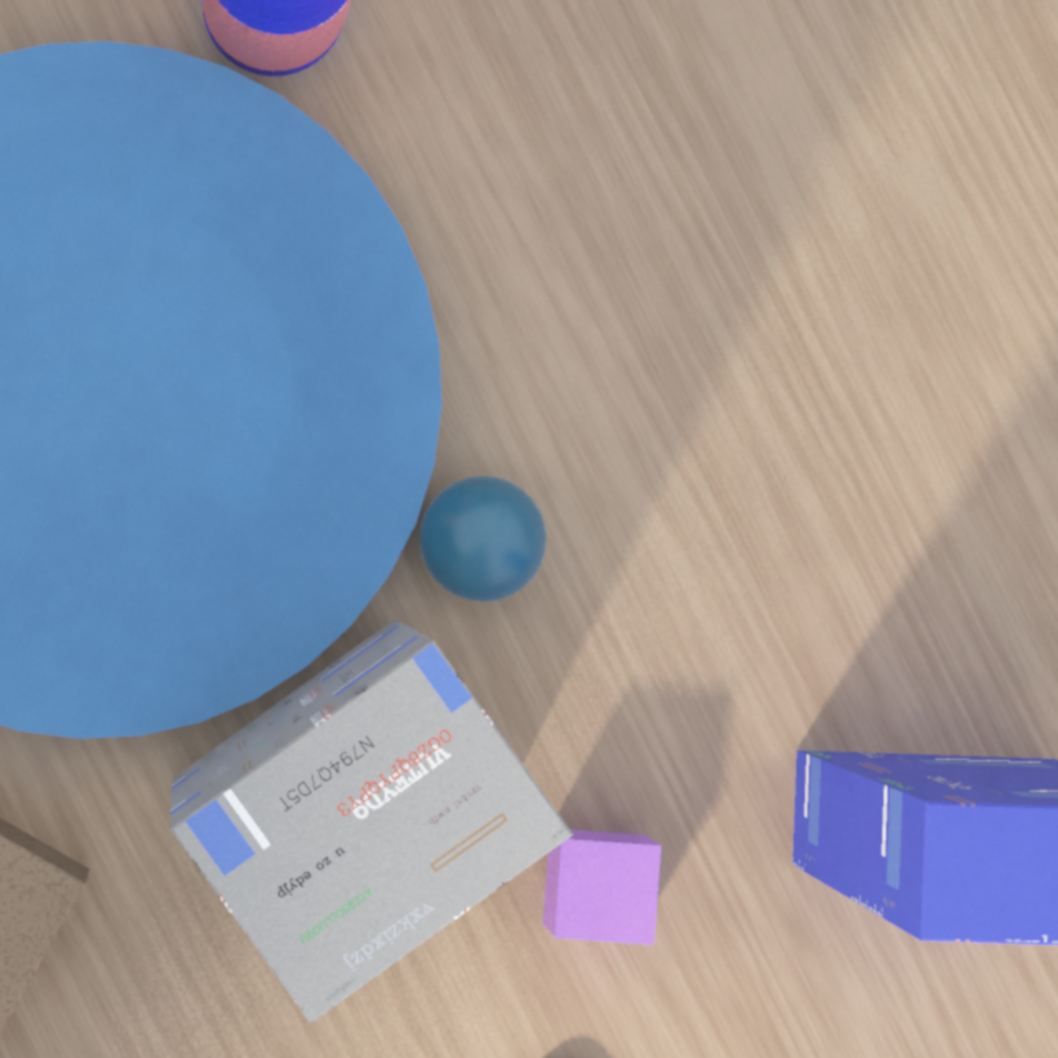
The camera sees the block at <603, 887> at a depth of 1.006 m.
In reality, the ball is 0.042 m wide.
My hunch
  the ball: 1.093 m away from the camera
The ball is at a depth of 0.995 m.
